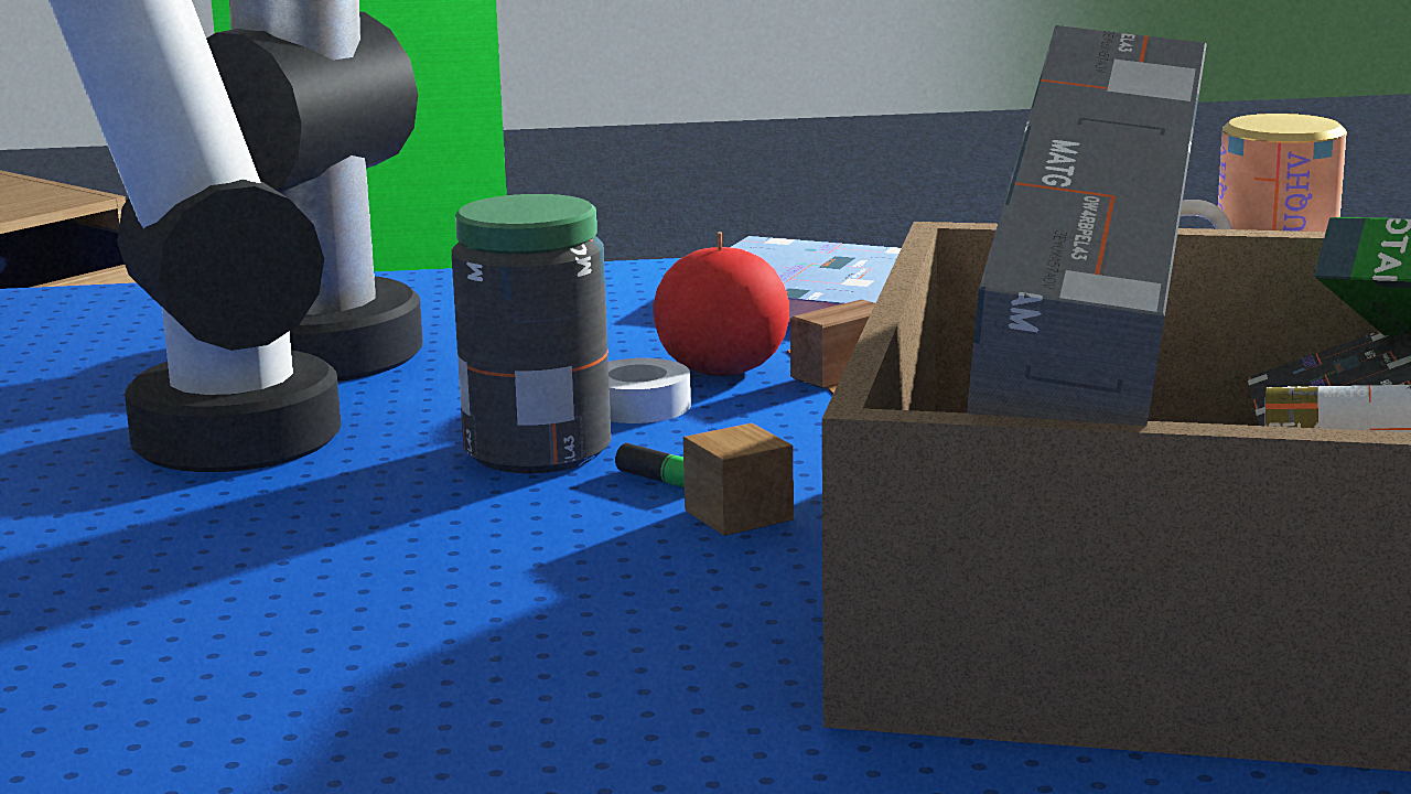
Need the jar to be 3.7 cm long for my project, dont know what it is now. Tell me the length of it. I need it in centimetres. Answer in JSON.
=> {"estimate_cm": 13.9}
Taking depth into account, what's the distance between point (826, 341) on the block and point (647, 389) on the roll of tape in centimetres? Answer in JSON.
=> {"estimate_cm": 11}
